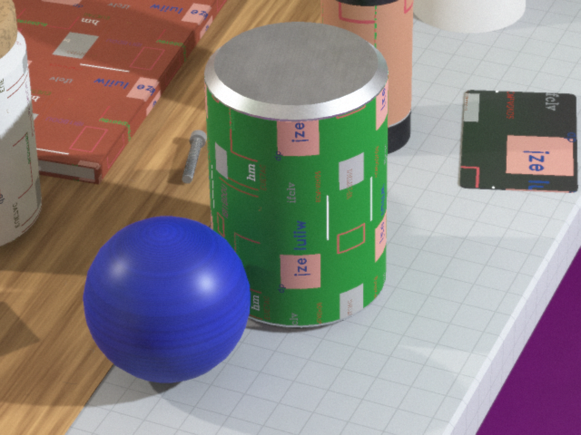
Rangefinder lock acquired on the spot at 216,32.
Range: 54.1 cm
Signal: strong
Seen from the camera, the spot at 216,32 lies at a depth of 54.1 cm.
